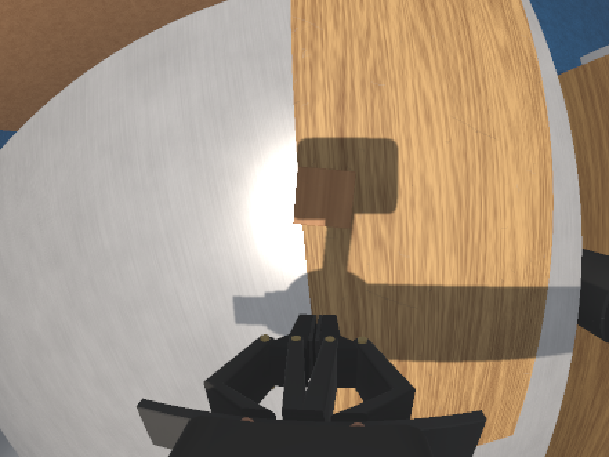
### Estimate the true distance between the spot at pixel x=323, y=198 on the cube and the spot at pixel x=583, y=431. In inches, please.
around 32.9 inches

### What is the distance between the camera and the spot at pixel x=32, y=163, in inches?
around 8.5 inches

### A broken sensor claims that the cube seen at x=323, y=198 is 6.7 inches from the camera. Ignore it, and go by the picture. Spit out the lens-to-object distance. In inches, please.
around 6.4 inches

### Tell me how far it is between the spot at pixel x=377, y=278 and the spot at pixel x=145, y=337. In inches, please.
around 8 inches

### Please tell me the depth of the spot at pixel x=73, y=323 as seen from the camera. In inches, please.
around 9.1 inches

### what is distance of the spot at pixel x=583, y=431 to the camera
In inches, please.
around 13.2 inches

